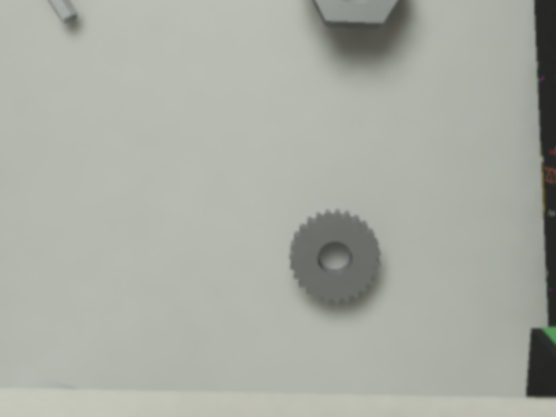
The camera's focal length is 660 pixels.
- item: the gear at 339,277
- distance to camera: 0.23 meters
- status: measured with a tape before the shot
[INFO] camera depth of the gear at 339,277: 0.23 meters
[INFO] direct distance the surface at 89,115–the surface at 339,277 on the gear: 0.11 meters
